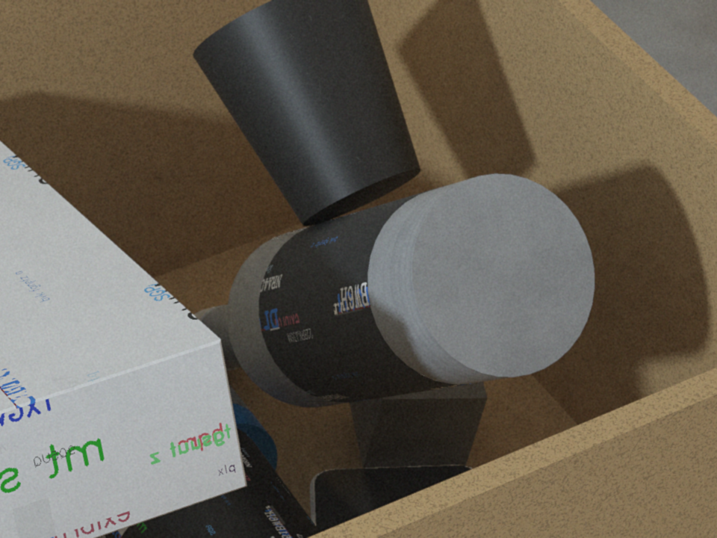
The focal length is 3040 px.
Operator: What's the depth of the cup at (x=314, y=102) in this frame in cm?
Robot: approx. 121 cm
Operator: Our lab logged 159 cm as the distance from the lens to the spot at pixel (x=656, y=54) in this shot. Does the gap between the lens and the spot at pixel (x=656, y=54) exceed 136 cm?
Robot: yes
